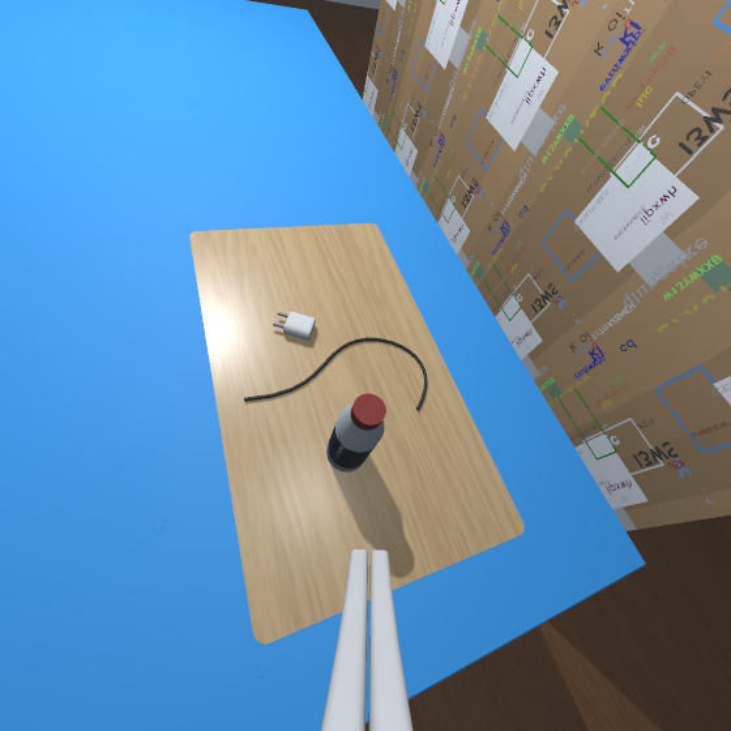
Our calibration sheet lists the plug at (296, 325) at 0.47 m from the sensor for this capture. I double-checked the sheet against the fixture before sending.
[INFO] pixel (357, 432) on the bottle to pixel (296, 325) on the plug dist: 0.201 m
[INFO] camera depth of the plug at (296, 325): 0.47 m
